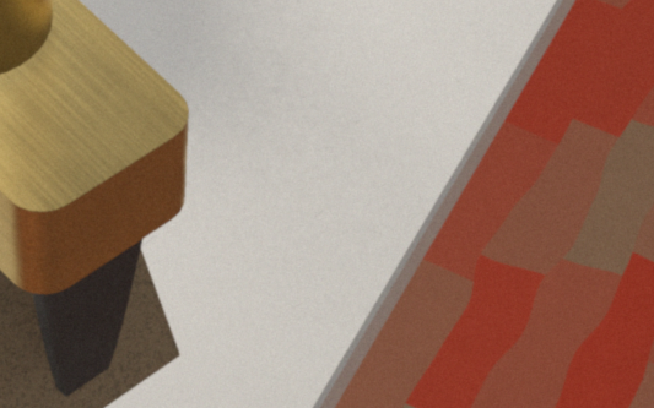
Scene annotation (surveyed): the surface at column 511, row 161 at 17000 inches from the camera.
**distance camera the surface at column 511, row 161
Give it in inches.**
That 17000 inches doesn't fit this picture. I'd estimate 82.3 inches.

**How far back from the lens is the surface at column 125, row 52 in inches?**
25.4 inches

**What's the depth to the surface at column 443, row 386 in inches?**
76.2 inches

